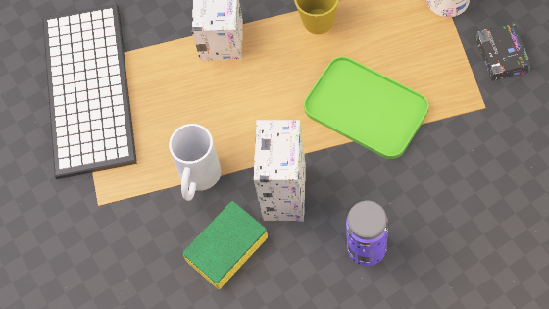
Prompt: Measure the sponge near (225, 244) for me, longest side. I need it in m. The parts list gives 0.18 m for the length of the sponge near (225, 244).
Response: 0.18 m

